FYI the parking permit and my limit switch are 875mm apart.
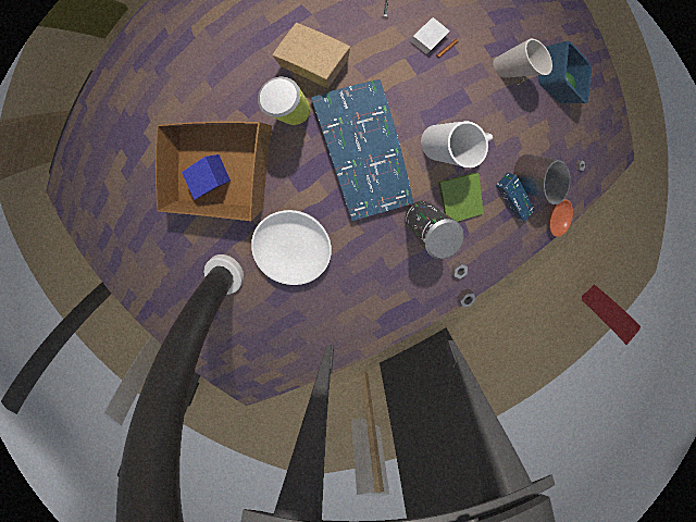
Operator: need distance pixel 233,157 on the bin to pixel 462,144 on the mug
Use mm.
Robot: 404mm
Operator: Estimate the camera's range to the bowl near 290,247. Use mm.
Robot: 462mm
